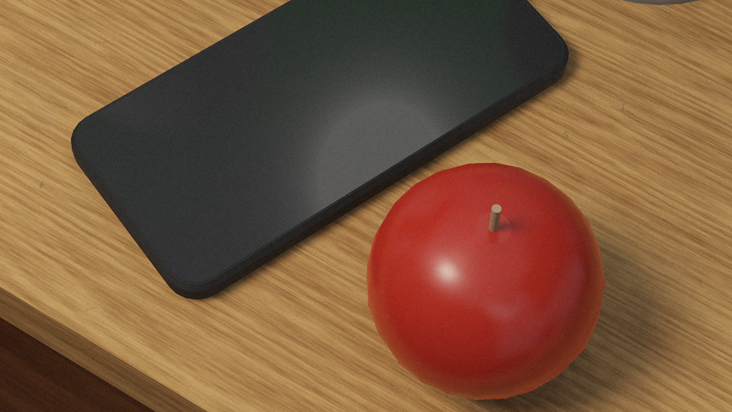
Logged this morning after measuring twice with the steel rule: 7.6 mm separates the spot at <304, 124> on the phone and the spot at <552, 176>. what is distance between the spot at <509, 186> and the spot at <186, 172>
about 10.6 cm
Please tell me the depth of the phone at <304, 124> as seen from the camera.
about 52.5 cm
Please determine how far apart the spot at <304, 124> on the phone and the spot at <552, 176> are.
About 7.6 cm, going by the photo. Is 7.6 mm a typo?
